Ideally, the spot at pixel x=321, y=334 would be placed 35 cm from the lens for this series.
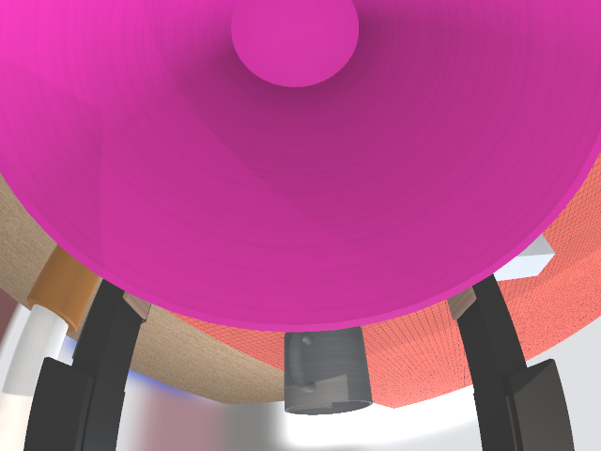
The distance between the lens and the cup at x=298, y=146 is 8 cm.
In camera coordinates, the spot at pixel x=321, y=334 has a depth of 25 cm.
